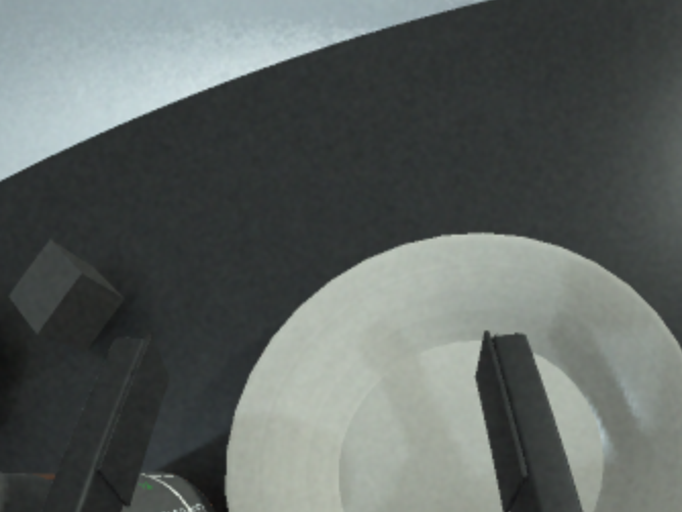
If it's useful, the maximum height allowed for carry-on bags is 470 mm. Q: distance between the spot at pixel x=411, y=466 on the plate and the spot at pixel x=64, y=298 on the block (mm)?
159
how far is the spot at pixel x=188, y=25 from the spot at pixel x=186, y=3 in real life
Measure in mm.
139
